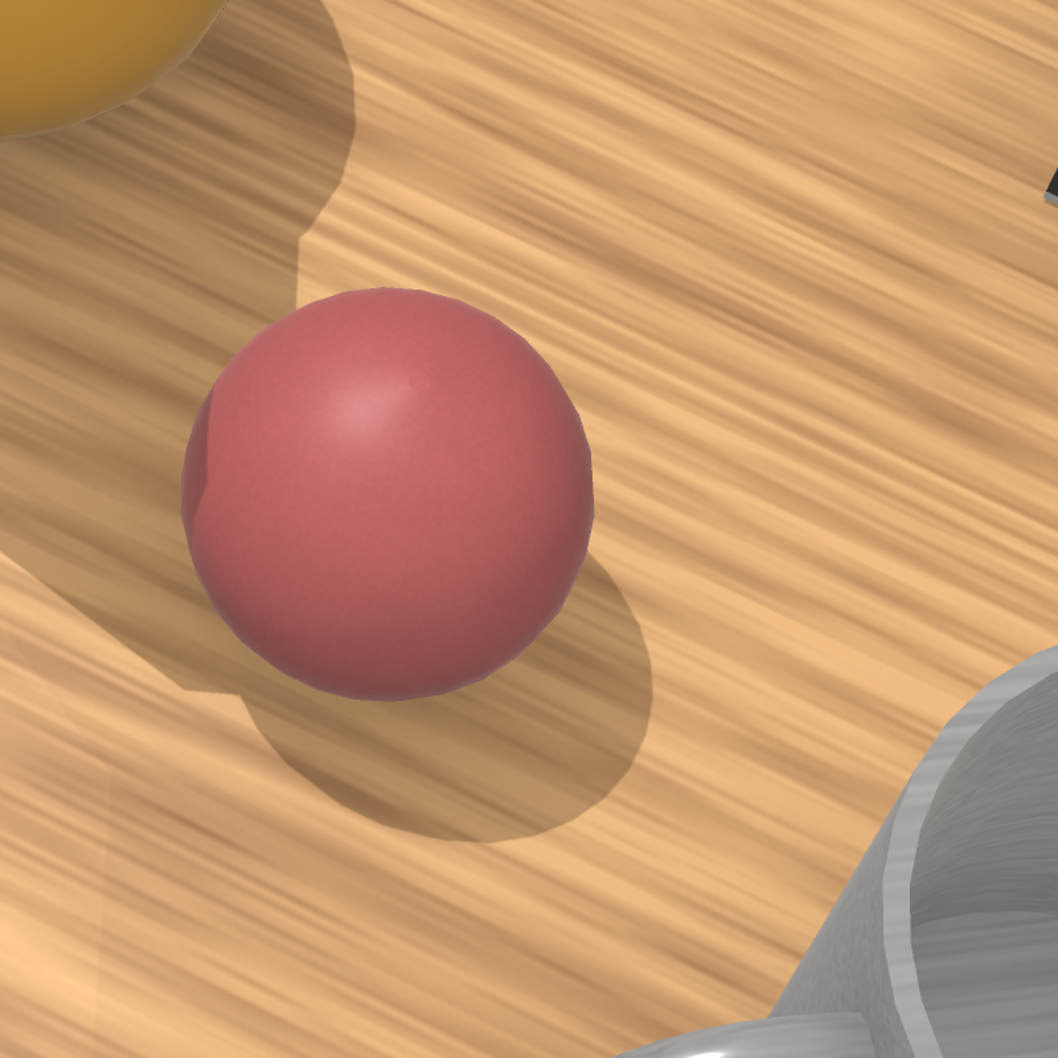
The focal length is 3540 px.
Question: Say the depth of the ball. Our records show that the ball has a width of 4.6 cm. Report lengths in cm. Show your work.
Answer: Real span = 4.6 cm (as stated)
Endpoints: (241, 641), (533, 349)
Apparent span = √((533 − 241)² + (641 − 349)²) = 413 px
Distance from the camera = focal length × real span ÷ apparent span = 3540 × 4.6 ÷ 413 = 39.4 cm
